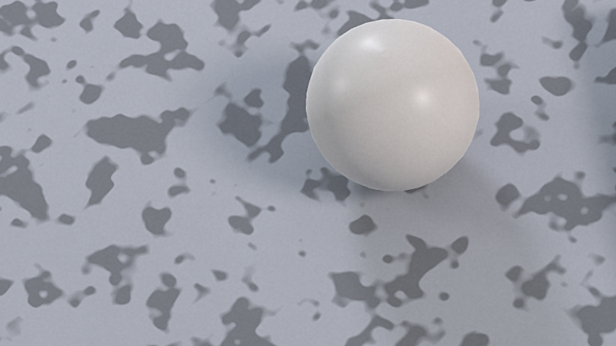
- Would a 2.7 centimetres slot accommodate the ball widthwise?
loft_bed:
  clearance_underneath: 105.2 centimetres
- No
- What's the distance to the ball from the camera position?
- Roughly 50.1 centimetres.
